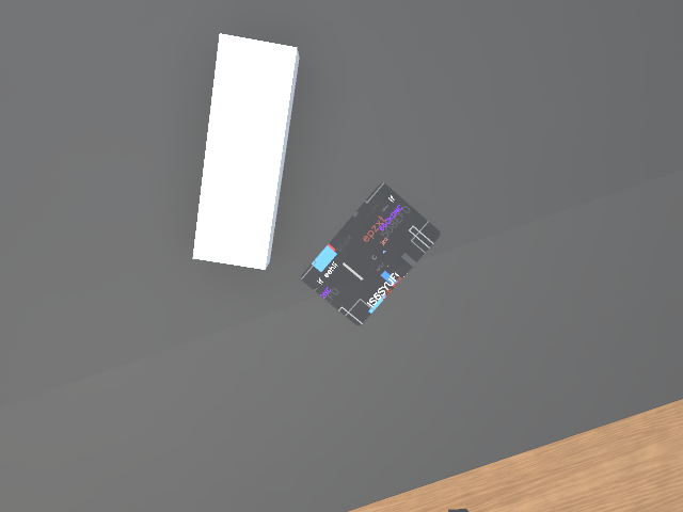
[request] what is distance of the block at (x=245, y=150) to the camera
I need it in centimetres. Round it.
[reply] 30 cm
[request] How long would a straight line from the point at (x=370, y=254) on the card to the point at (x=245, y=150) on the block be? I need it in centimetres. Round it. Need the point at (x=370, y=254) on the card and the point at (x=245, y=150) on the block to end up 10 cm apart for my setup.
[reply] 11 cm
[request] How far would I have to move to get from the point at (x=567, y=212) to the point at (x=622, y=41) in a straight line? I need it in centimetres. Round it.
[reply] 11 cm
